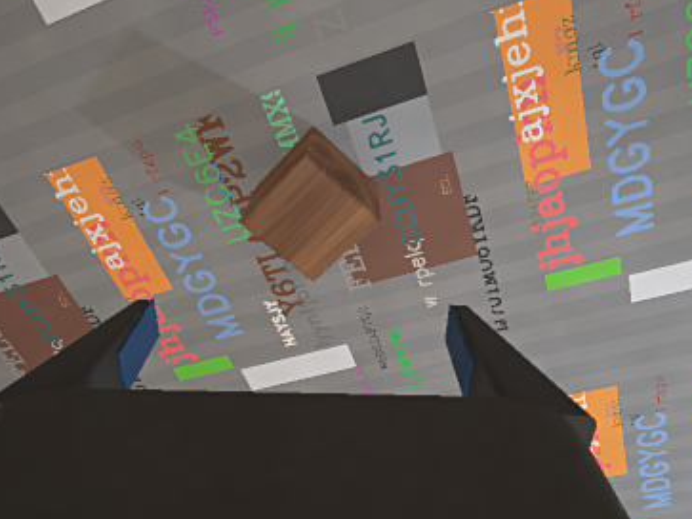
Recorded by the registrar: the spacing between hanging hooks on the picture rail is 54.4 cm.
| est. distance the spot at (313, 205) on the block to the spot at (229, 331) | 14.3 cm. |
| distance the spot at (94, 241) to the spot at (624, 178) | 31.6 cm. |
